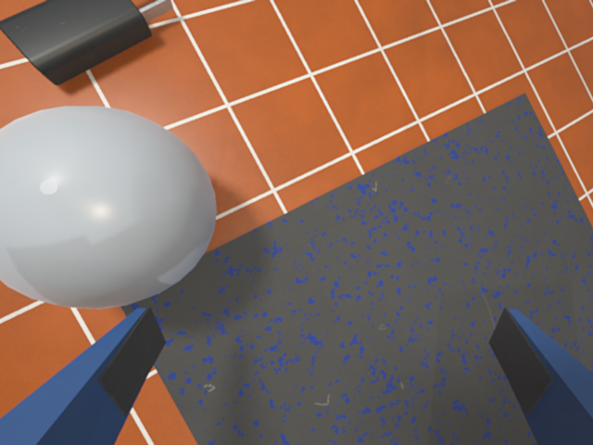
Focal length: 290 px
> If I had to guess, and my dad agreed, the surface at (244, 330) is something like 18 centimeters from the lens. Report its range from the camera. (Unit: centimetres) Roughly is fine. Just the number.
14
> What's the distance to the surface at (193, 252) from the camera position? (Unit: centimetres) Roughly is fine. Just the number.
10
